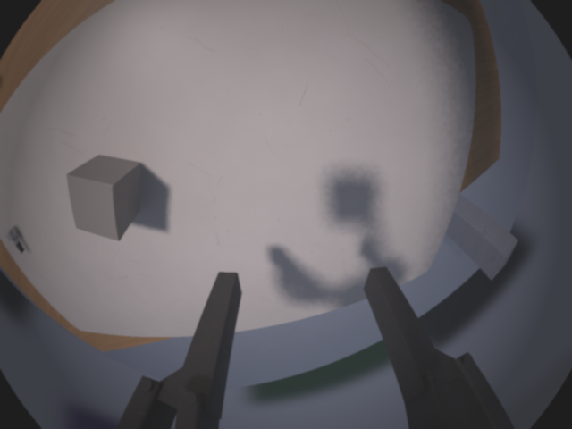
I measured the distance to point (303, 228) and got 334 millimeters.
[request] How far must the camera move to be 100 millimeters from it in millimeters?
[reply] 234
